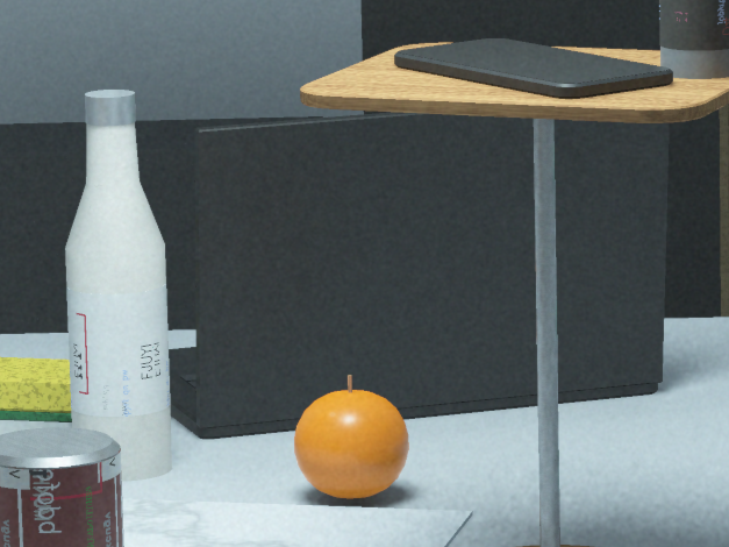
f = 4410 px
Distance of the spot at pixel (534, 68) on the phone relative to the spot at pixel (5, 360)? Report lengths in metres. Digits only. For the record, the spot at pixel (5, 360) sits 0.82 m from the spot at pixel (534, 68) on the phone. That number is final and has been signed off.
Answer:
0.82
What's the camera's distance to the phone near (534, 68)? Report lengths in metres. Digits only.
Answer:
2.87
